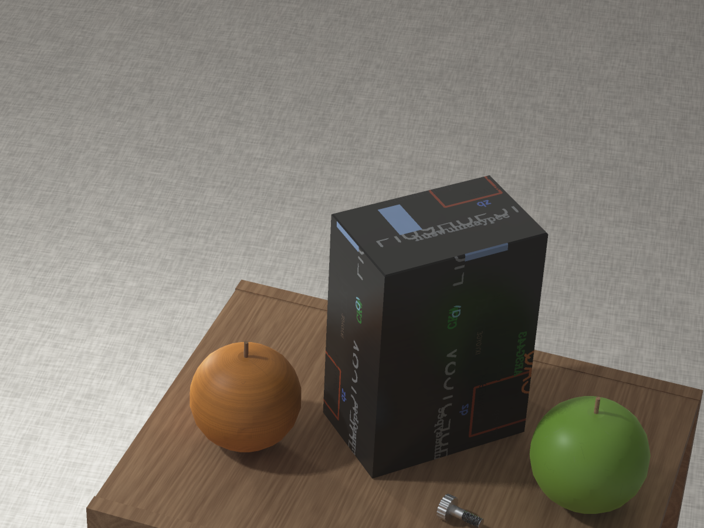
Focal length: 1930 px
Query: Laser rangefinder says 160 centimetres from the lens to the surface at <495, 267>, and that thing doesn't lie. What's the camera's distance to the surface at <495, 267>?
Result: 160 centimetres
